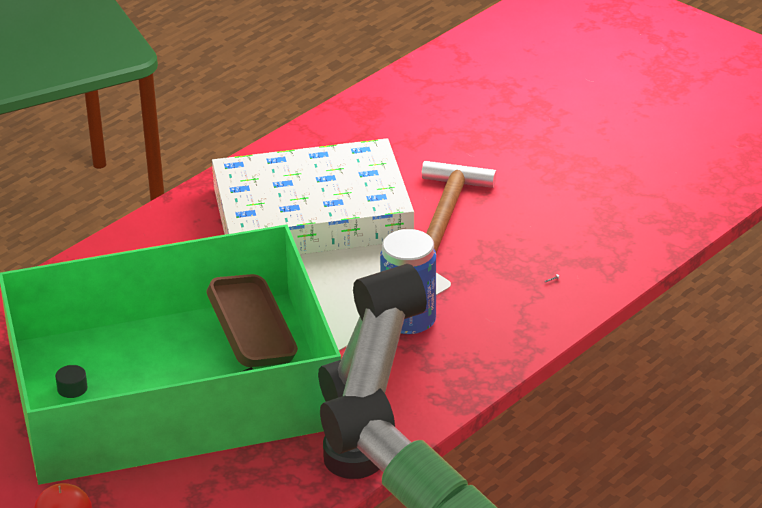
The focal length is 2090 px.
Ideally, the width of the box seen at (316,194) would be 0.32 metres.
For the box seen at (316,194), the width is 0.27 metres.
